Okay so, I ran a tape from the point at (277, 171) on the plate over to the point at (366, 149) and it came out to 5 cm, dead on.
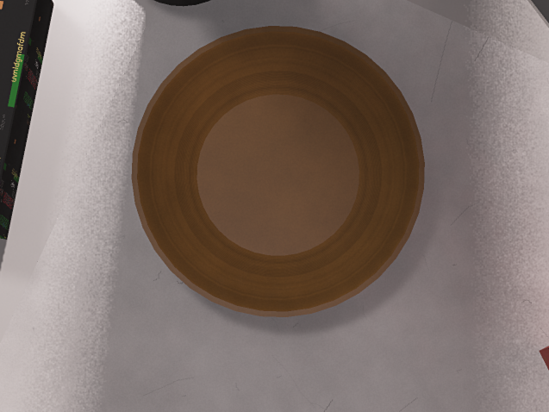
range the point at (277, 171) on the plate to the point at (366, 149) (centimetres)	5
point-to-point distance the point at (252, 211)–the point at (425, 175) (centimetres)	10
